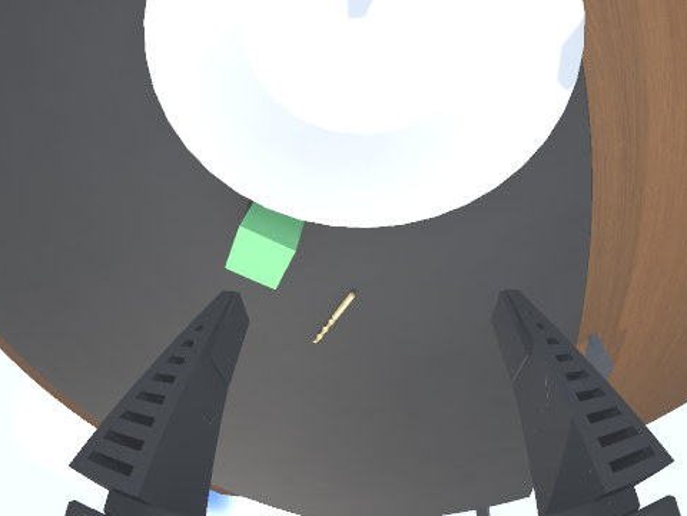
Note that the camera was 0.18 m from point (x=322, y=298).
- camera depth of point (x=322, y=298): 0.18 m
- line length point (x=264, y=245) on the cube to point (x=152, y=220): 0.076 m
